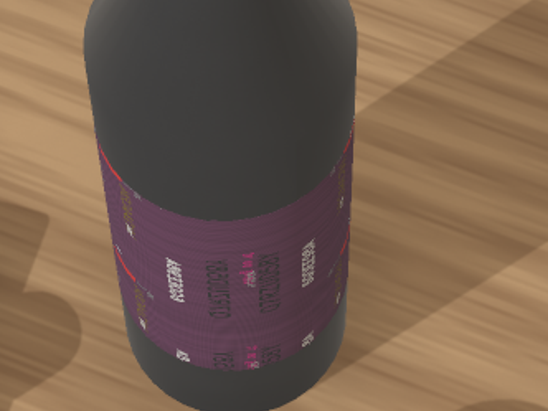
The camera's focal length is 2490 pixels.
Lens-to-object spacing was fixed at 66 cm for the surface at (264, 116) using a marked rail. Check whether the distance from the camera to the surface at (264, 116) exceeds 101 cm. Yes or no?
no

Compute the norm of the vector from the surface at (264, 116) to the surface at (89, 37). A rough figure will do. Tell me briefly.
Straight line: 6 cm.

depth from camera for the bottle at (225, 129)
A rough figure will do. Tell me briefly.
The camera is 66 cm from the bottle at (225, 129).

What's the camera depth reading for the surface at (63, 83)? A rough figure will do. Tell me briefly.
89 cm.

